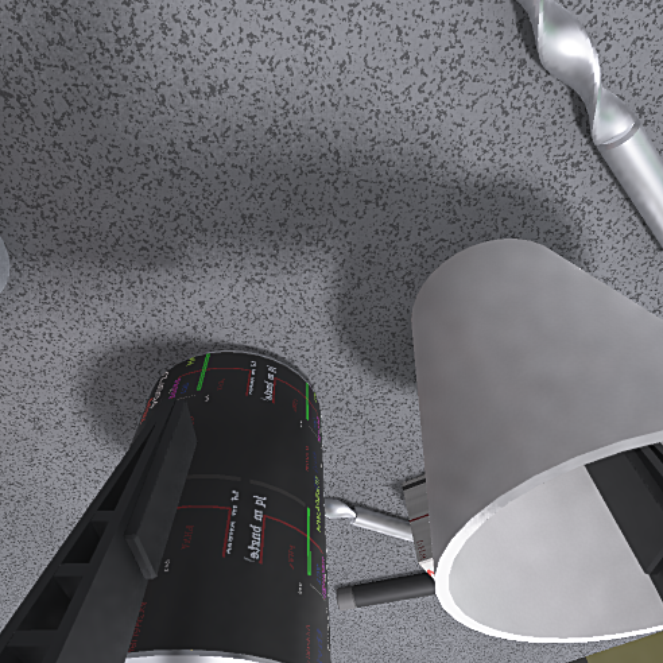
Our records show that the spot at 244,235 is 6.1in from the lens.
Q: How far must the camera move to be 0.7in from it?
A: 5.4in
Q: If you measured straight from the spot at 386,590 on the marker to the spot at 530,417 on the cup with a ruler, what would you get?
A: 10in
